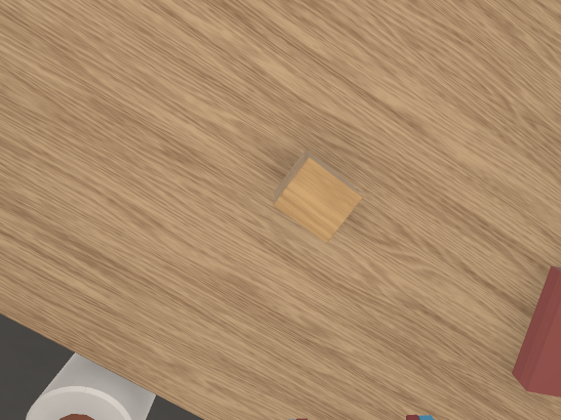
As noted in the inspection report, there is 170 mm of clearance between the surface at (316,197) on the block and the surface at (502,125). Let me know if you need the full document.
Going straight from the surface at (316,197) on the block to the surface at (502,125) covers 170 mm.
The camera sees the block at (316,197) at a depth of 329 mm.
